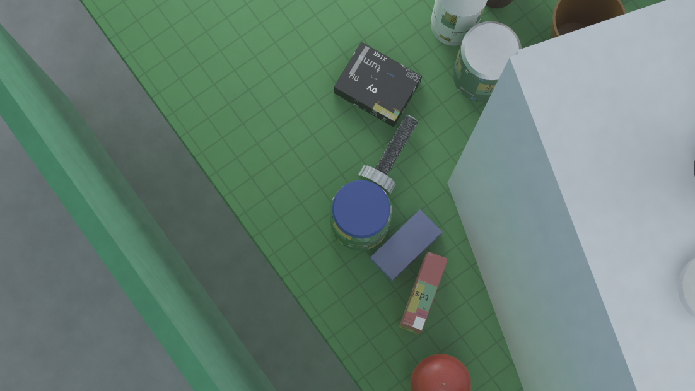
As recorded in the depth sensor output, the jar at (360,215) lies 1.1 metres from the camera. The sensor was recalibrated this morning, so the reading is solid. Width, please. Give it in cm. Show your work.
Depth = 110.0 cm (from the question)
Opposite edges: (330, 215), (391, 215)
Apparent span = 391 - 330 = 61 px
Focal length ≈ 1130 px
Physical span = depth * apparent span / focal length = 110.0 * 61 / 1130 = 5.9 cm
